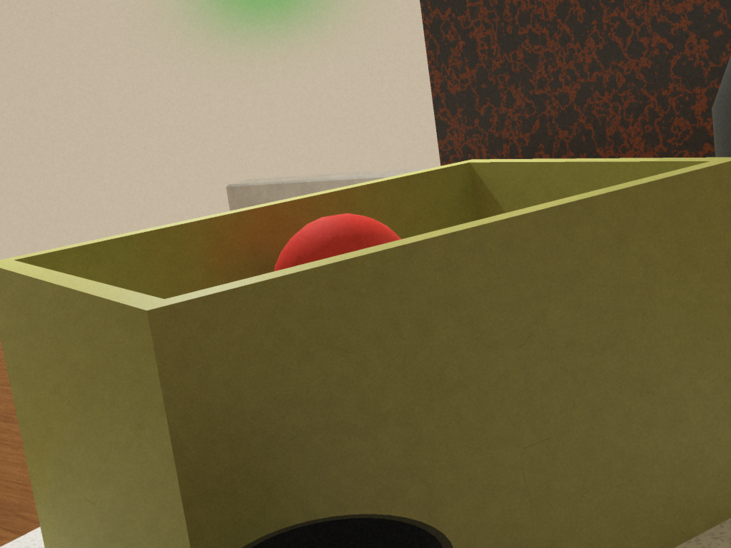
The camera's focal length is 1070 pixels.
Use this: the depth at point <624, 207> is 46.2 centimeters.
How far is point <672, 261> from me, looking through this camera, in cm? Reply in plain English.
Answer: The camera is 48.2 centimetres from point <672, 261>.
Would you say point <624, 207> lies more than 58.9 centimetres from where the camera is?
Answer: no
